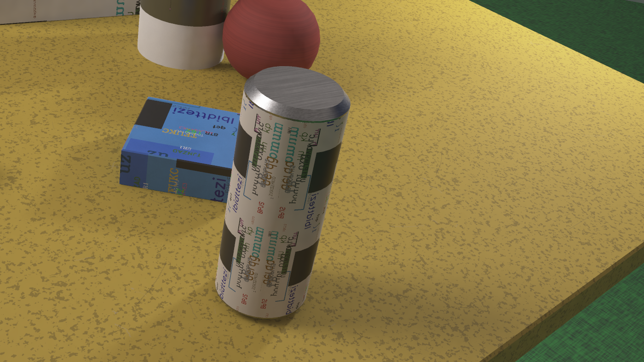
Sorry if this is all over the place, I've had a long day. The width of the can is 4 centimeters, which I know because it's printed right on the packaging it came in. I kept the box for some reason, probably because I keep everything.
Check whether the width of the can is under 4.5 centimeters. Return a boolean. true
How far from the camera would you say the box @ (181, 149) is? 41.2 centimeters
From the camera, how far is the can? 30.9 centimeters
